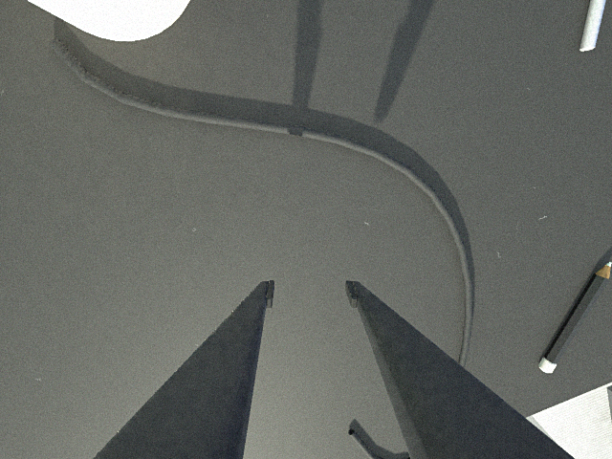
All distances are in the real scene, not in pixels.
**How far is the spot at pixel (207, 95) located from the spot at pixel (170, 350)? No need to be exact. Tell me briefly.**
Looks like 15 cm.

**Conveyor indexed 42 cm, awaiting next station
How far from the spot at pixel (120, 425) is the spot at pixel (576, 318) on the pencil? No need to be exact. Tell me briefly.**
About 32 cm, straight-line.

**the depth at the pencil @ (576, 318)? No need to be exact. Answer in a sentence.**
It's roughly 19 cm from the lens.

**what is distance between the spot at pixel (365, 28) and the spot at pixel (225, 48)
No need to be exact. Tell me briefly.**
Looks like 7 cm.

